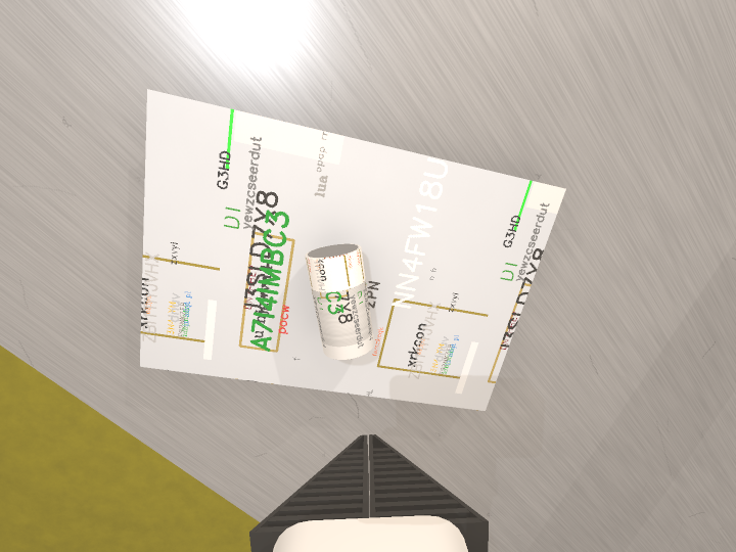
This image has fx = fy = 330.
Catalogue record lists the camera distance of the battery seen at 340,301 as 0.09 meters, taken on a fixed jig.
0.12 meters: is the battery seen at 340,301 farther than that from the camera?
No
